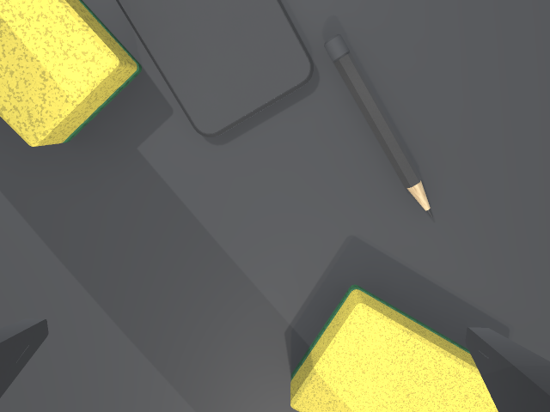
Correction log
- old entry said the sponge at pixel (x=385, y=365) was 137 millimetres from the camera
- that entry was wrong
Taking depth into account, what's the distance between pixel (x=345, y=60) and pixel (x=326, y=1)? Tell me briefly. Just about 33 millimetres.
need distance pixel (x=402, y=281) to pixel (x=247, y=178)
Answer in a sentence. It's about 107 millimetres.
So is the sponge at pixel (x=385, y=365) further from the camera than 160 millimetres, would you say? Yes
